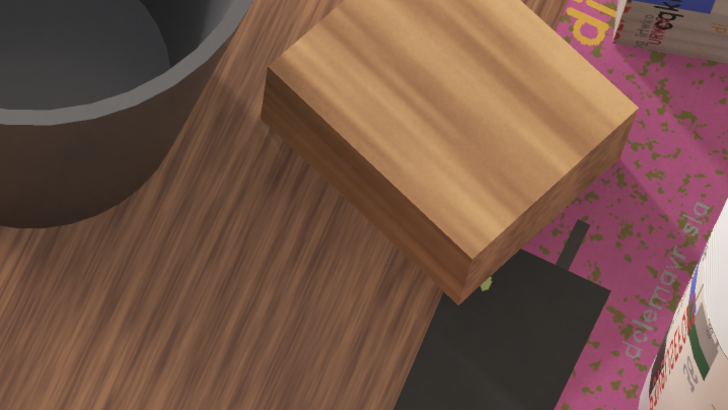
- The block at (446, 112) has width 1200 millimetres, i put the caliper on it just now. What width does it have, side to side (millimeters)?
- 1200 millimetres can't be right. It looks like about 60 millimetres.
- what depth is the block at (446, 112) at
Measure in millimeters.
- 679 millimetres
